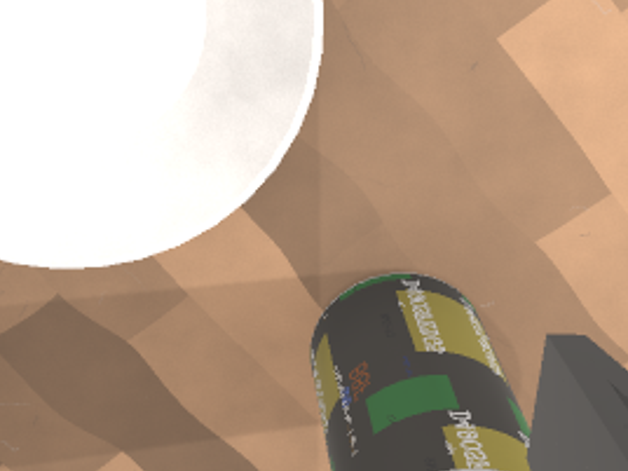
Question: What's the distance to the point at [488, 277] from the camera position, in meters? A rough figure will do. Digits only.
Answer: 0.45

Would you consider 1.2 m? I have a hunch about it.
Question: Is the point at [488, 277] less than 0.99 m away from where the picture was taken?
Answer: Yes.

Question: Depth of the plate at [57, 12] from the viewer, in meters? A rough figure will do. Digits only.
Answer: 0.38

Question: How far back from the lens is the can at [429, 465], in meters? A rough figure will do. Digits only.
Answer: 0.35

